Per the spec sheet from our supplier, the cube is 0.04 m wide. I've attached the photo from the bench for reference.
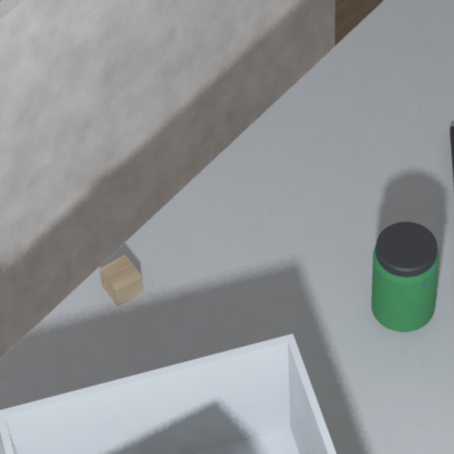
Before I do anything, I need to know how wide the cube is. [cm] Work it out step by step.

True size = 4.0 cm (from the question)
So the width is 4.0 cm.
